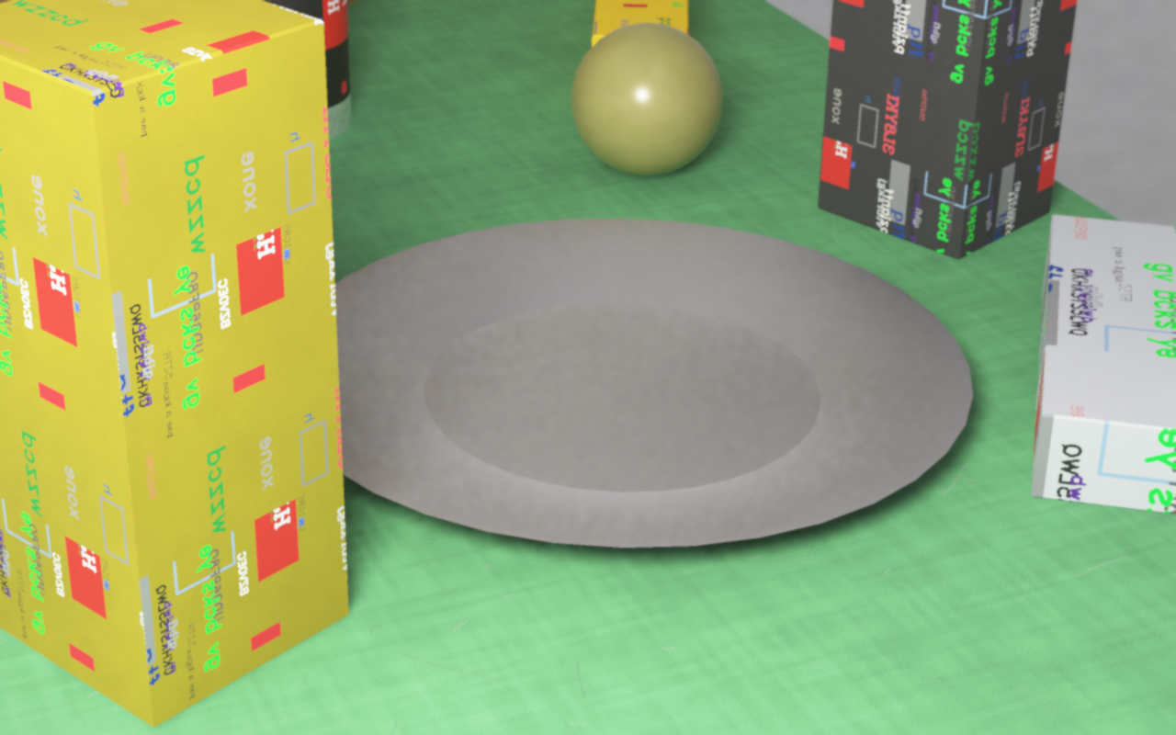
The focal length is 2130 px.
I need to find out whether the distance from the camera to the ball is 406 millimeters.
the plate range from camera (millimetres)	768
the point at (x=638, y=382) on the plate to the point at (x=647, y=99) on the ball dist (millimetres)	181
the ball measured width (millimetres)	65
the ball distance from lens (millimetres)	904
